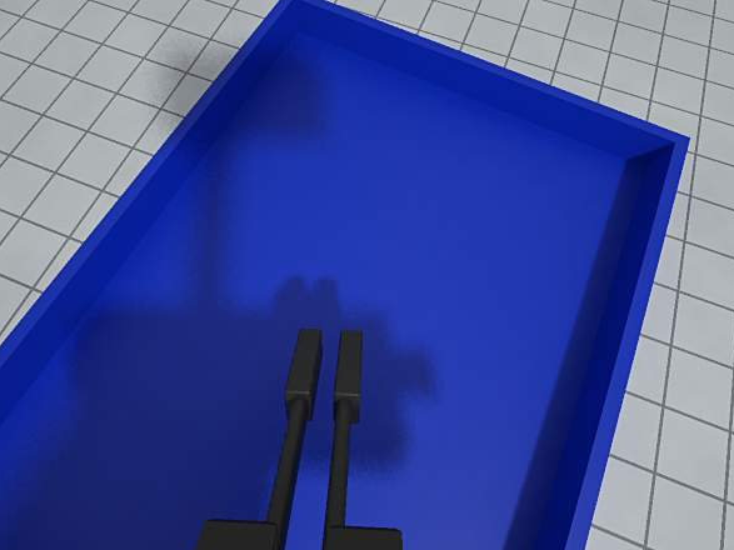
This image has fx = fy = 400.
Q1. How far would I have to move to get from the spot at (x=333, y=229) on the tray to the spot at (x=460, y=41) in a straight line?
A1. roughly 13 cm

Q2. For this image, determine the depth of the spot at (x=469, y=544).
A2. roughly 14 cm

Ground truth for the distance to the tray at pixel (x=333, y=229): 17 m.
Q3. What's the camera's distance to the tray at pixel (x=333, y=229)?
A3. Roughly 17 cm. The 17 m figure must have the wrong number or unit.

